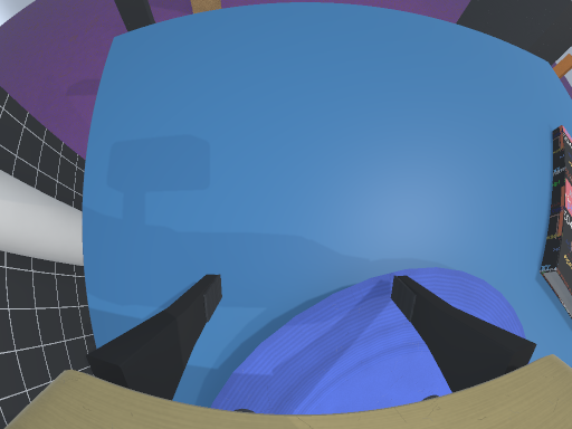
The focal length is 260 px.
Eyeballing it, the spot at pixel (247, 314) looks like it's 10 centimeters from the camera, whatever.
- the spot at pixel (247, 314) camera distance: 14 centimeters
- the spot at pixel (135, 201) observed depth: 15 centimeters
